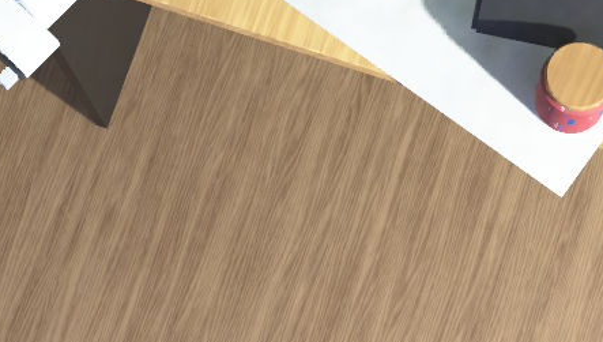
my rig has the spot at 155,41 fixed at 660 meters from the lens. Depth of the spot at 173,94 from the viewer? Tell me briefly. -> Close to 3.33 meters.
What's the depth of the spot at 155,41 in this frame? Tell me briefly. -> 660 meters can't be right. It looks like about 3.35 meters.
